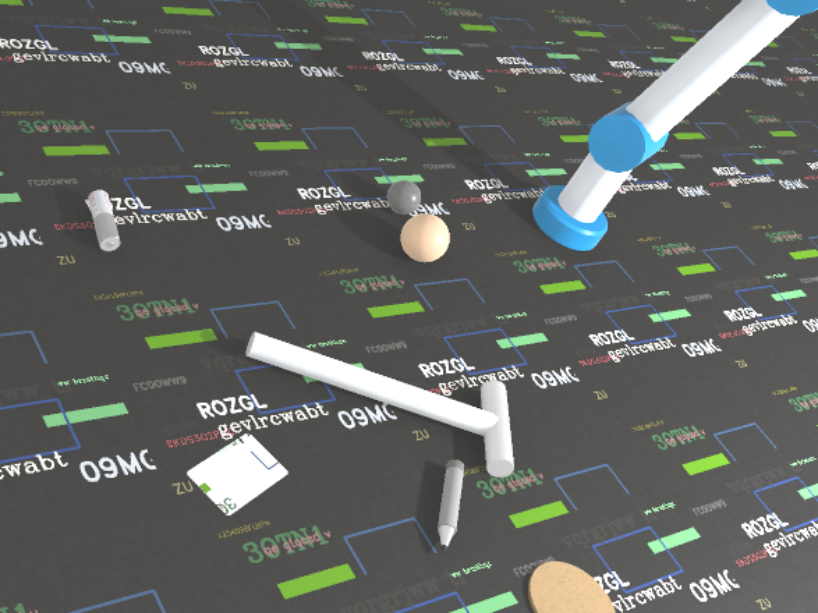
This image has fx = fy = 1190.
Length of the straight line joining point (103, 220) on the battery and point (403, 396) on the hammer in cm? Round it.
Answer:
Roughly 35 centimeters.
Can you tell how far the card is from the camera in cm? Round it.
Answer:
Around 105 centimeters.
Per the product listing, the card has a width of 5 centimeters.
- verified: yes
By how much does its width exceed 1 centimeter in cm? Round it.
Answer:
Going by the figure you gave, it's 4 centimeters.
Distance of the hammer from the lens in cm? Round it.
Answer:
Depth: 114 centimeters.
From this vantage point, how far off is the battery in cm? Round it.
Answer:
That's 115 centimeters.
